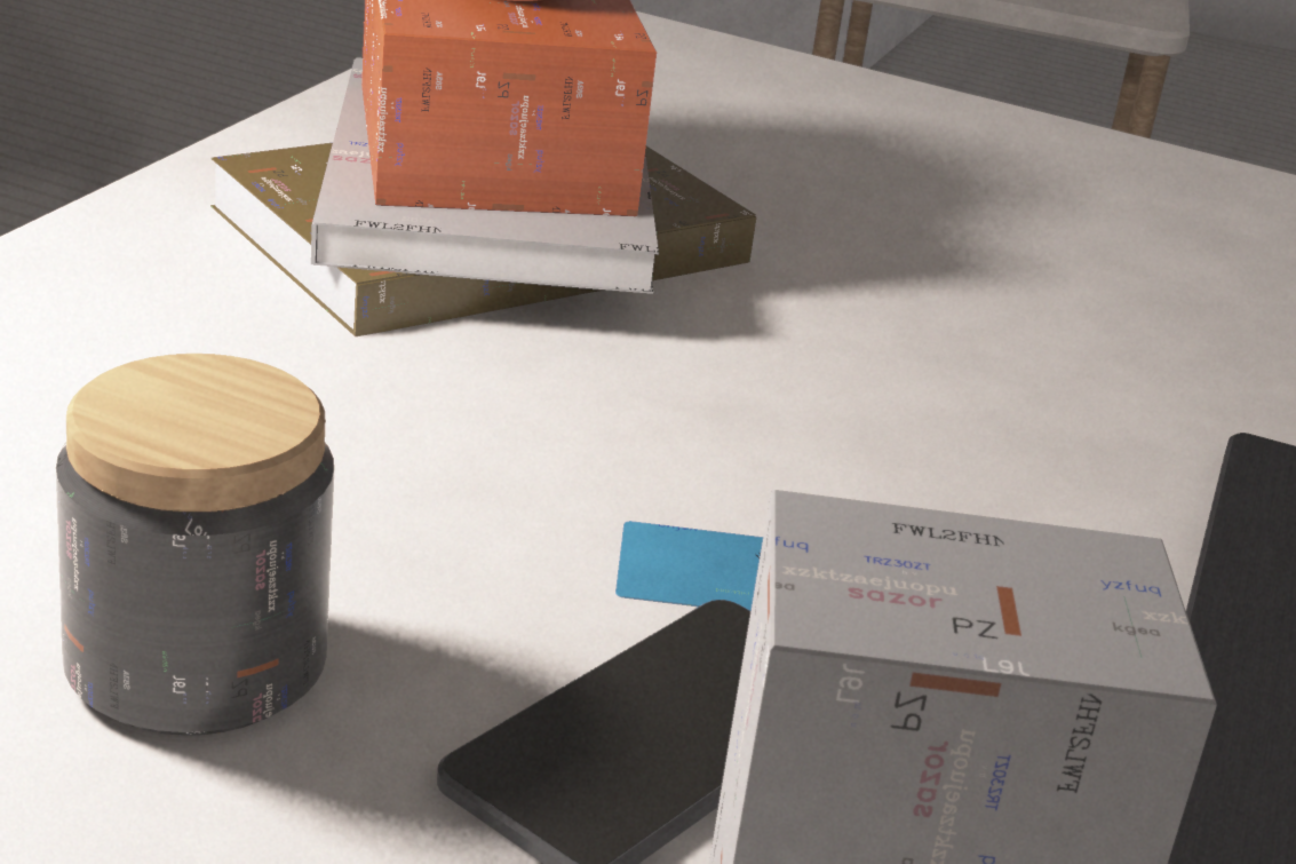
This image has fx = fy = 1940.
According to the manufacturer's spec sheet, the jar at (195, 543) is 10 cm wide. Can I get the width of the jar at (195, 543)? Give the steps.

Actual span = 10.0 cm (given)
No estimate is needed, so the answer is 10.0 cm.
